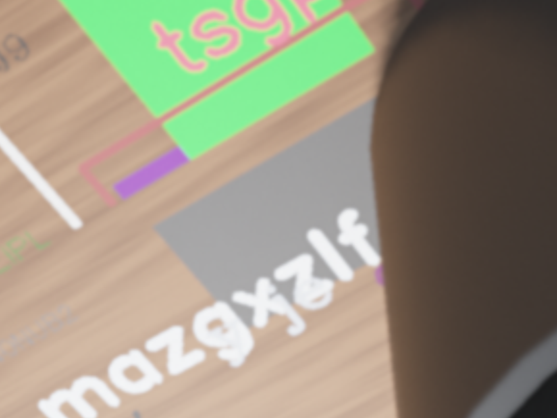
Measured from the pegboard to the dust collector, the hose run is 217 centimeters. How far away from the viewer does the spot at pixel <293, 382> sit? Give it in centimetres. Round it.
23 centimeters.
